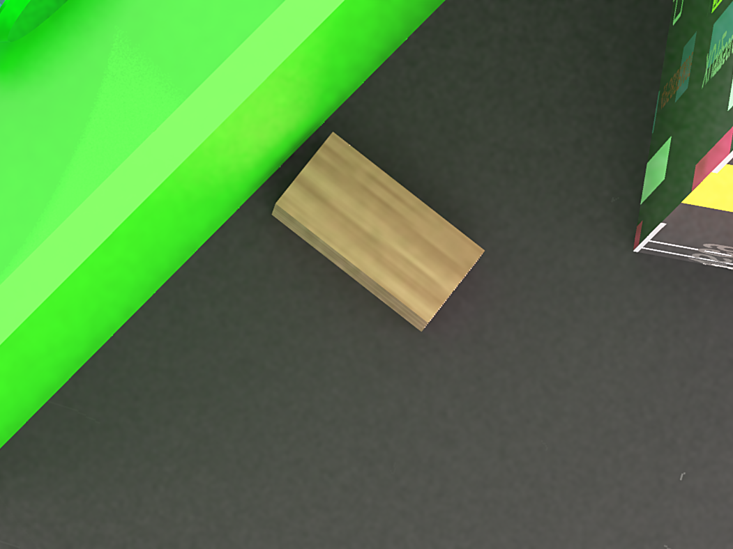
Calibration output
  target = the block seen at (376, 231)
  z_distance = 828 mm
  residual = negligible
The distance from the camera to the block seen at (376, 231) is 828 mm.
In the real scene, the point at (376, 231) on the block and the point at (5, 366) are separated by 141 mm, point to point.
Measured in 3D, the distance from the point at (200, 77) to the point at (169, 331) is 57 mm.
